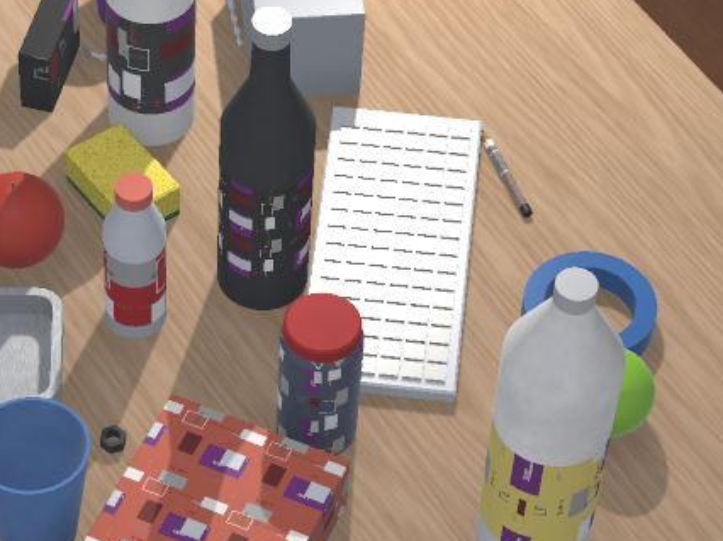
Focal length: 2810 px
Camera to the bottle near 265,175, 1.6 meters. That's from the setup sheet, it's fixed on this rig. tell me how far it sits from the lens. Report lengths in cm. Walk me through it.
Depth ≈ 160.0 cm, as given
There's nothing to calculate: the depth is 160.0 cm.
